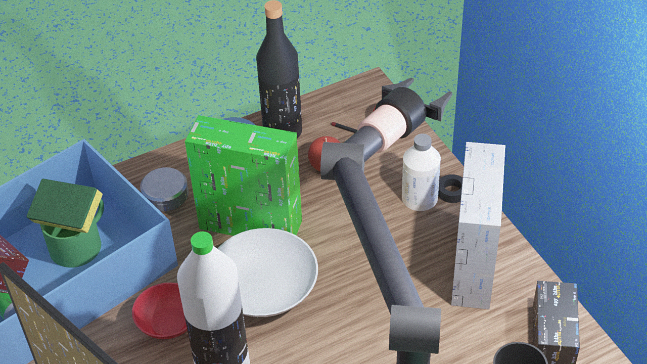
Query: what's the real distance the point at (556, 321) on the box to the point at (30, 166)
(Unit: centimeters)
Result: About 176cm apart.
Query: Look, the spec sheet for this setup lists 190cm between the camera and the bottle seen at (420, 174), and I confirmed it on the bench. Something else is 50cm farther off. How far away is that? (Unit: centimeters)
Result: It works out to 240cm.
